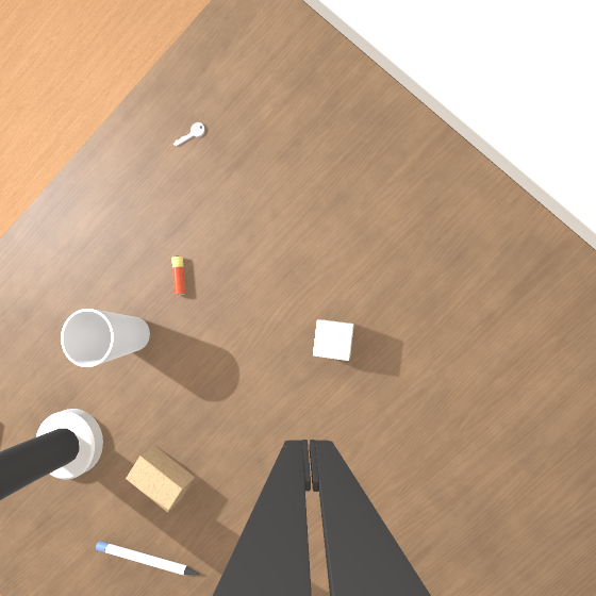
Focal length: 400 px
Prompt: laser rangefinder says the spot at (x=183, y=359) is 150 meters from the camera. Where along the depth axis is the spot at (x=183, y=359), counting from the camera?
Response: About 0.533 meters, going by the photo. Is 150 meters a typo?

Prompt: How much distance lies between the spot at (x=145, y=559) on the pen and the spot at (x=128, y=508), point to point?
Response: 0.067 meters

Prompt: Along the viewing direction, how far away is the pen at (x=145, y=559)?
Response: 0.519 meters

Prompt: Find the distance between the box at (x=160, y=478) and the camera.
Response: 0.49 meters

